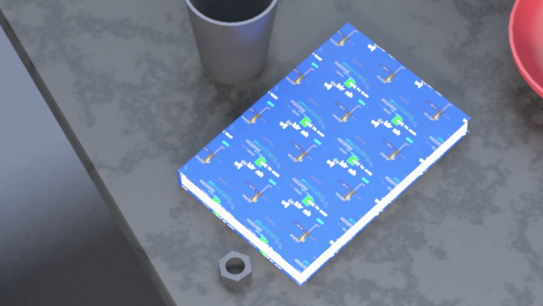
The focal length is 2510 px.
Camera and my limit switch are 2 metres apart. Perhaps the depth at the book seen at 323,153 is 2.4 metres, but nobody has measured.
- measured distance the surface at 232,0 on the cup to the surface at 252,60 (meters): 0.06
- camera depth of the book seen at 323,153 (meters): 2.14
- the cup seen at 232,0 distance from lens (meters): 2.2
